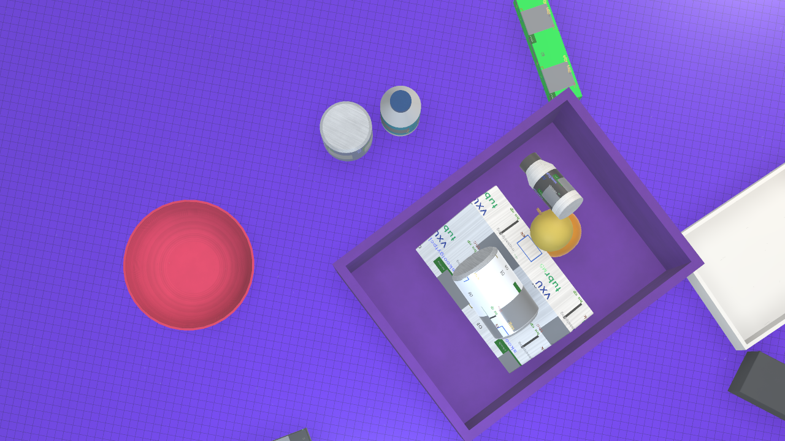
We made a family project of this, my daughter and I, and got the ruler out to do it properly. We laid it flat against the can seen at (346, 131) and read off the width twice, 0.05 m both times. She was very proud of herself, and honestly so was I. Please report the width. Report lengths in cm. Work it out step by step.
Physical size = 5.0 cm (as stated)
No estimate is needed, so the answer is 5.0 cm.
